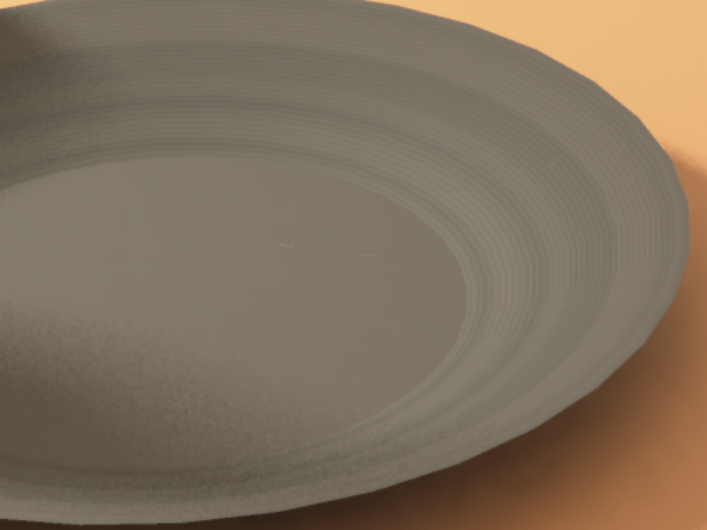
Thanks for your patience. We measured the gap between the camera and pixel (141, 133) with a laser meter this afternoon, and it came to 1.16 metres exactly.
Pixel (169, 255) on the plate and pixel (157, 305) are 0.02 metres apart.
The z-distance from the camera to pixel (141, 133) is 1.16 metres.
